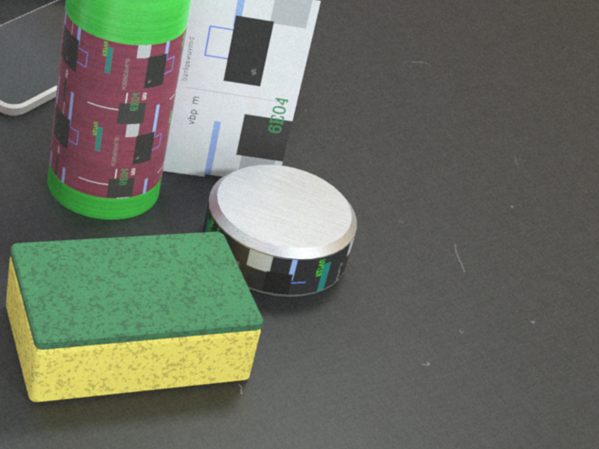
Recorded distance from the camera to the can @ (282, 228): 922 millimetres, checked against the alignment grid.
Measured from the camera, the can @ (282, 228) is 922 millimetres away.
